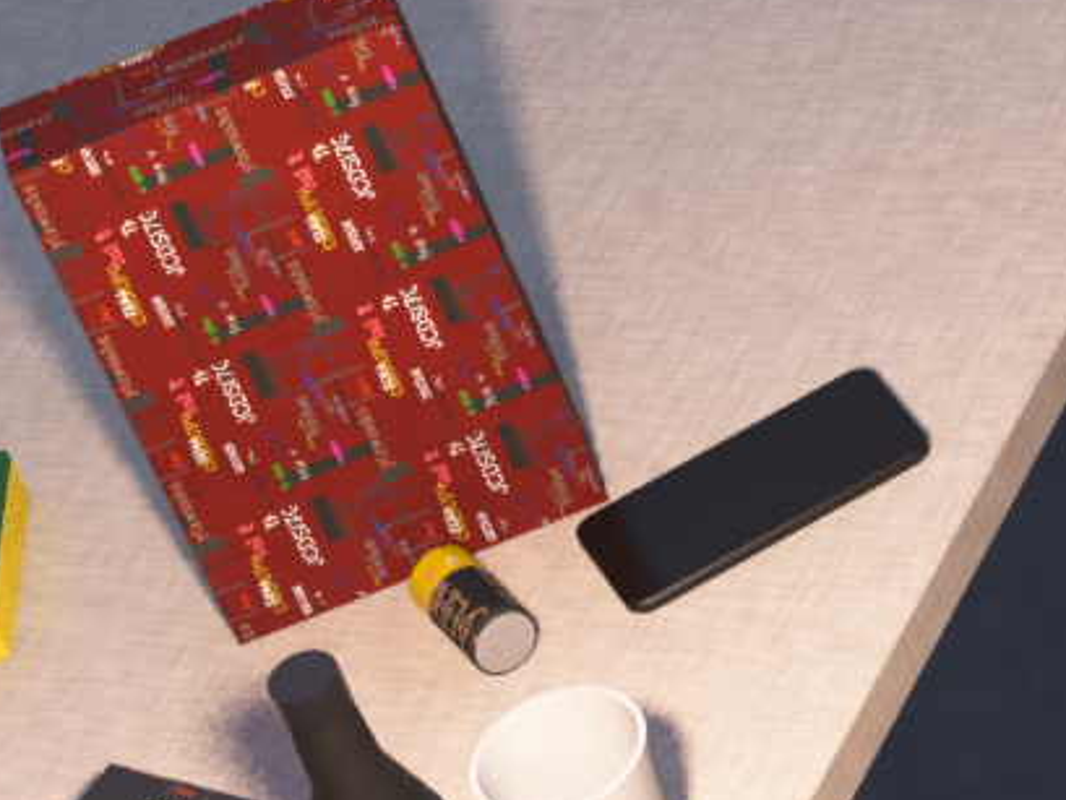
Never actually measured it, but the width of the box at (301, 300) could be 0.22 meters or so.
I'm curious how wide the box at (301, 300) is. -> 0.18 meters
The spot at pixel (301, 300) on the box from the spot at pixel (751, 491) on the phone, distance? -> 0.22 meters
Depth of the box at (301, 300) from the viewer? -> 3.33 meters
